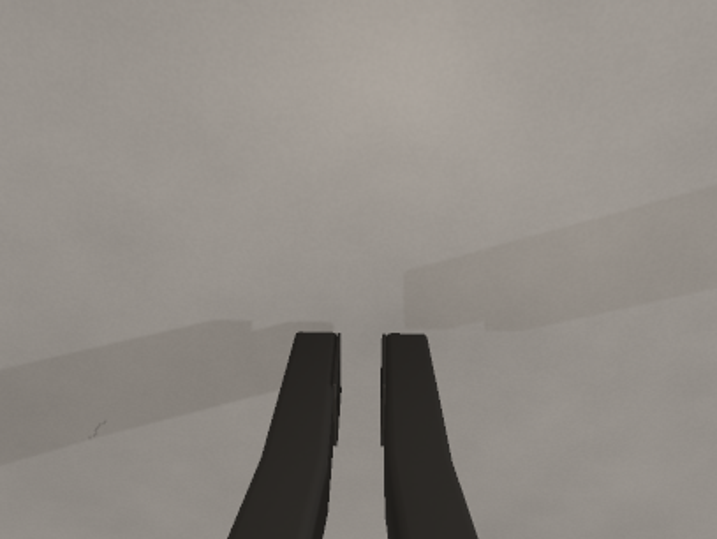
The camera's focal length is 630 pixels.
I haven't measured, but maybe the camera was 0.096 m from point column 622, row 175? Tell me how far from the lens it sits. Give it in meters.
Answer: ~0.115 m
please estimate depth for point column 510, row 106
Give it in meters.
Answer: ~0.108 m
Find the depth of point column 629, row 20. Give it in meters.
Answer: ~0.098 m
